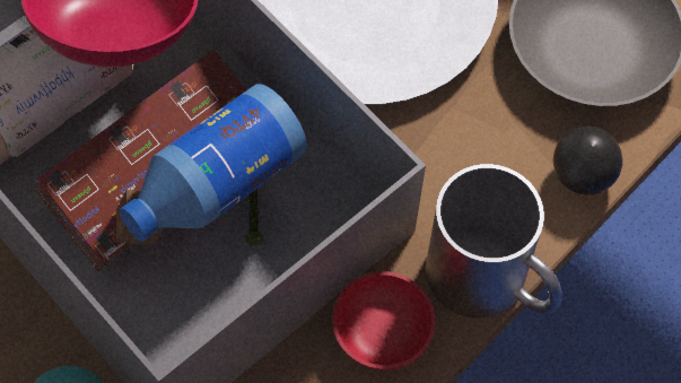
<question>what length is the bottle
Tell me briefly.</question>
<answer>close to 0.15 meters</answer>
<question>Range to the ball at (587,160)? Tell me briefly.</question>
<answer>Around 1.36 meters.</answer>
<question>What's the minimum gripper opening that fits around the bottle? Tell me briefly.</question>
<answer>0.07 meters, roughly.</answer>
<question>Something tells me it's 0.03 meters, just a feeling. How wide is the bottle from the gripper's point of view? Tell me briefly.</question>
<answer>About 0.07 meters across.</answer>
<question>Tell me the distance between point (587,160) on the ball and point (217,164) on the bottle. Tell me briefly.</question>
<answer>Around 0.31 meters, point to point.</answer>
